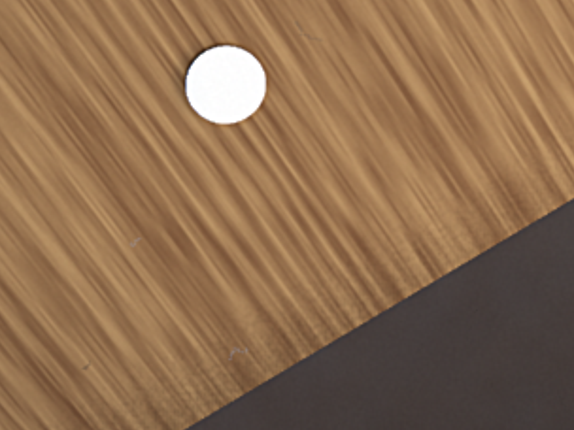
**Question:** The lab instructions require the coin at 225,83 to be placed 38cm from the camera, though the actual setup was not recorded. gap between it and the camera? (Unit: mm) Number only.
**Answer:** 307

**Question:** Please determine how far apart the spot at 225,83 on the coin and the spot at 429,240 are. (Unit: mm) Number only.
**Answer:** 76

